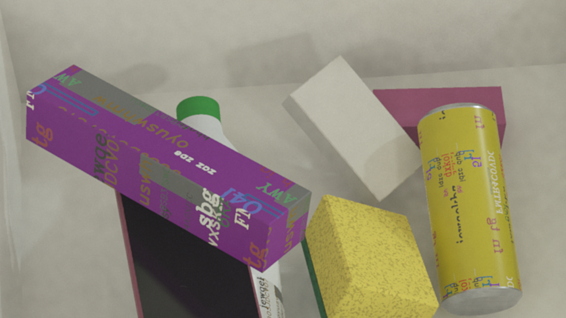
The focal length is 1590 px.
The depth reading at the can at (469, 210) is 102.4 cm.
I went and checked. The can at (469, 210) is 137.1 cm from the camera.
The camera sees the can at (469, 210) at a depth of 137.1 cm.
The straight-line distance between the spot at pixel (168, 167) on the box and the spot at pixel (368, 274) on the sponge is 19.4 cm.
